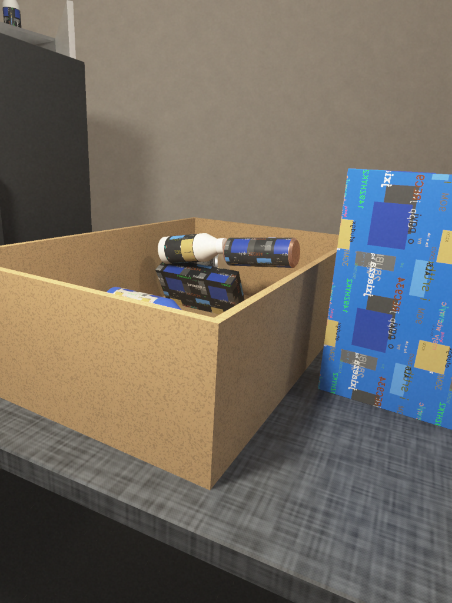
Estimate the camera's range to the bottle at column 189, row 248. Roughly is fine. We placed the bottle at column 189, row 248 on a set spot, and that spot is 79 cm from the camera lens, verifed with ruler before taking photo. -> 79 cm
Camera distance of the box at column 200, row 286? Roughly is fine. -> ~82 cm
